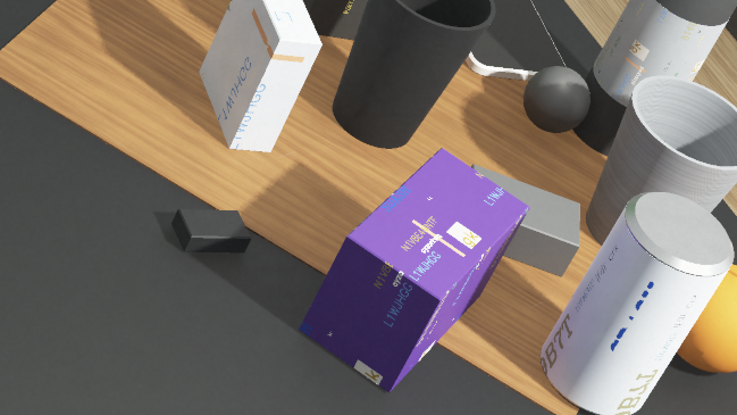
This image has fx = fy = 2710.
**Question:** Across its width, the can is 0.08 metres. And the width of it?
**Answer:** 0.08 metres

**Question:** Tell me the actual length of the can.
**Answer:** ~0.17 metres

